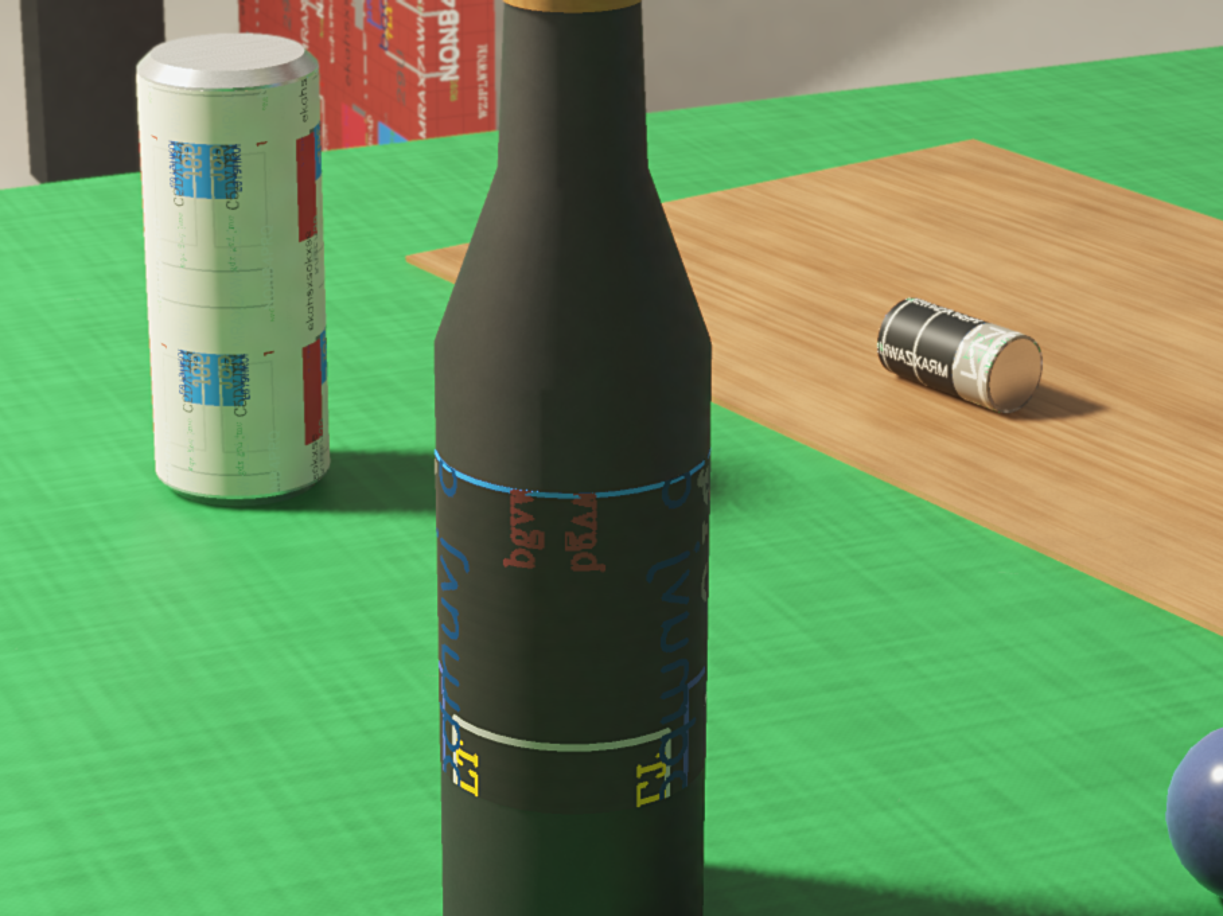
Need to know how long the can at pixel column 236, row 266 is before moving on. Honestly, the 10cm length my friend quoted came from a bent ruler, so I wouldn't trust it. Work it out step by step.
Distance from the camera ≈ 99.8 cm
Edges: (227, 33), (240, 504)
Size in the image = √((240 − 227)² + (504 − 33)²) = 471 px
Focal length ≈ 3370 px
Physical size = distance from the camera × size in the image / focal length = 99.8 × 471 / 3370 = 13.9 cm
